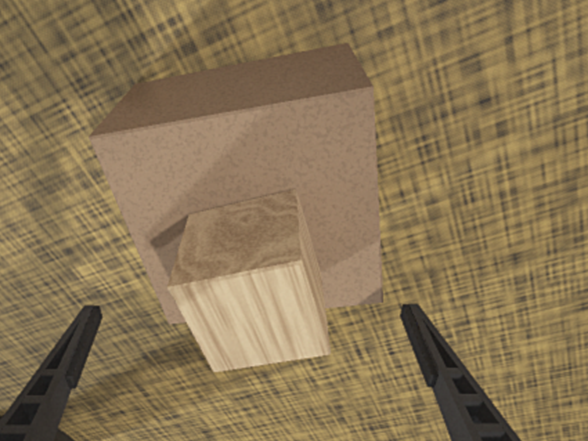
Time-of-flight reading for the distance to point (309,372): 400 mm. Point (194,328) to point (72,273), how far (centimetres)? I get 20.1cm.
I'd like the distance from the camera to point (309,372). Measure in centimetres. The answer is 40cm.
